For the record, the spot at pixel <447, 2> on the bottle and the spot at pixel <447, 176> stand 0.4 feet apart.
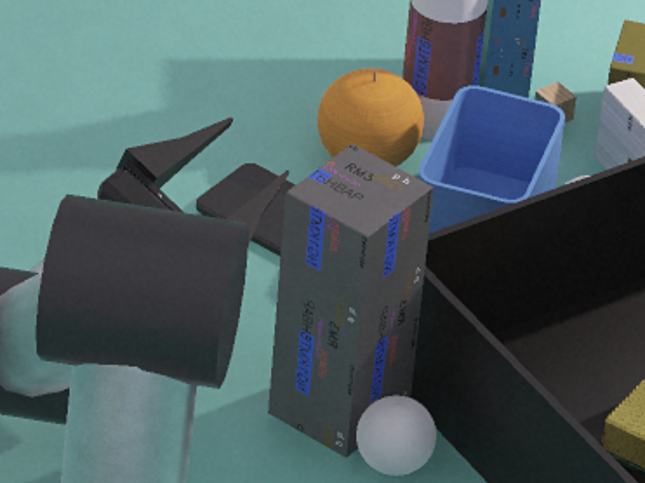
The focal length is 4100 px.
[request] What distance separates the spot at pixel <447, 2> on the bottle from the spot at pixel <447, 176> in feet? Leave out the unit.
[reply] 0.4
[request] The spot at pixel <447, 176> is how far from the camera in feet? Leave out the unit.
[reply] 9.3
